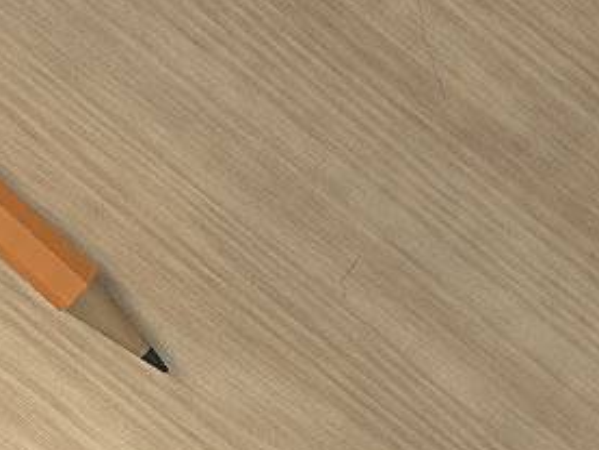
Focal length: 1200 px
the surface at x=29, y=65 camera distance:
20.8 cm
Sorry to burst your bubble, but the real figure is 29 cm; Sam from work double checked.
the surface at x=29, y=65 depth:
29 cm
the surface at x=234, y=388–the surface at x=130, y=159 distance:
6.4 cm
